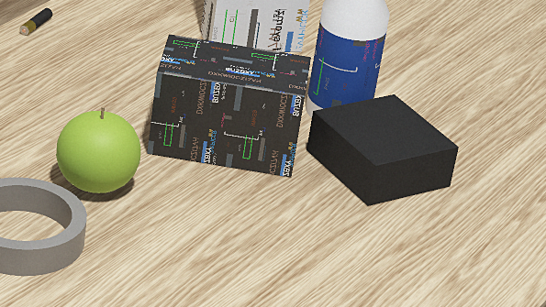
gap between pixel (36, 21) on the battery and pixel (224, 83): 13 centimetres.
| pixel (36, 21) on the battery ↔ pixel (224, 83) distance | 13 centimetres |
